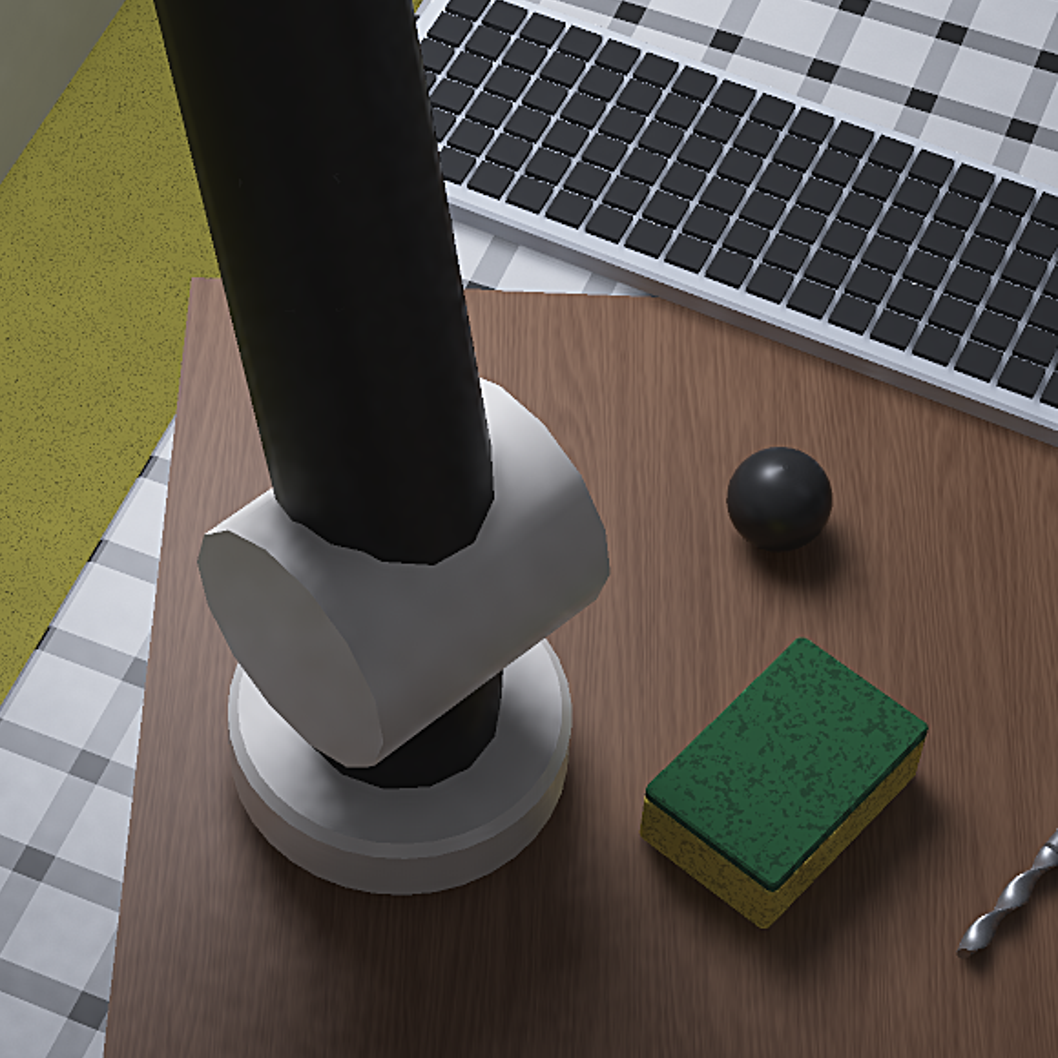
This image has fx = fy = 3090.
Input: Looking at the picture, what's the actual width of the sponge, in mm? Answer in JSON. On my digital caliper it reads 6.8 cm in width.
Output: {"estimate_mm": 68}
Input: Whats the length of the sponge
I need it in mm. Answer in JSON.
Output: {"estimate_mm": 102}
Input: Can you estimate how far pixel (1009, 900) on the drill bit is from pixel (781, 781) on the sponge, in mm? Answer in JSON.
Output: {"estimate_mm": 97}
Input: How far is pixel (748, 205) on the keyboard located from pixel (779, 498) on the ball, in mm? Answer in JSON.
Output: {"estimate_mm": 180}
